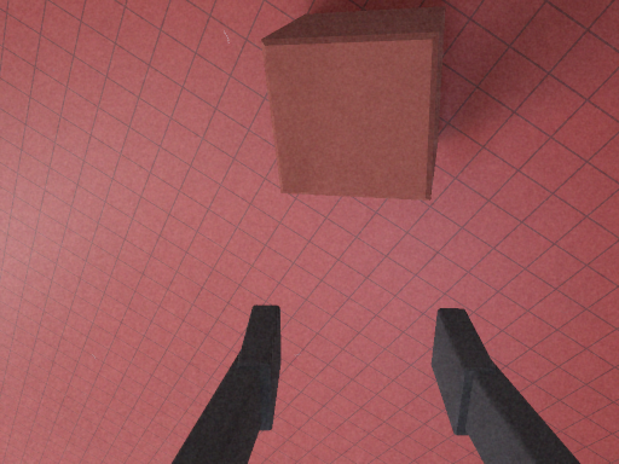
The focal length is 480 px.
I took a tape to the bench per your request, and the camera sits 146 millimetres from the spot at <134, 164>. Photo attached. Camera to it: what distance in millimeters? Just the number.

146

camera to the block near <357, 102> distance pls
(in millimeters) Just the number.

86

